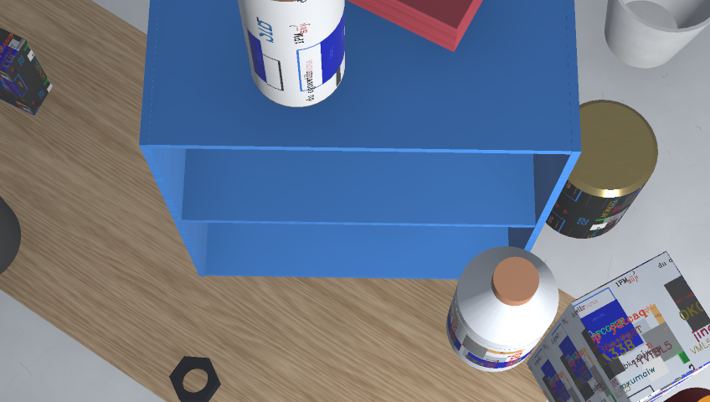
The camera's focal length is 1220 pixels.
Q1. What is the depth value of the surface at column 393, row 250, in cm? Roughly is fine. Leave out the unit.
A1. 94

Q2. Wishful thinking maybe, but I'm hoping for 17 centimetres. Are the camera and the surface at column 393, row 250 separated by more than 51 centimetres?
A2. yes

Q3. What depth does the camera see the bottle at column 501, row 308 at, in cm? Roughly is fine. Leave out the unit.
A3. 81

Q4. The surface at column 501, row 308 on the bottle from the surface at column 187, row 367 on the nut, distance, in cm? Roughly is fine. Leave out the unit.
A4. 25

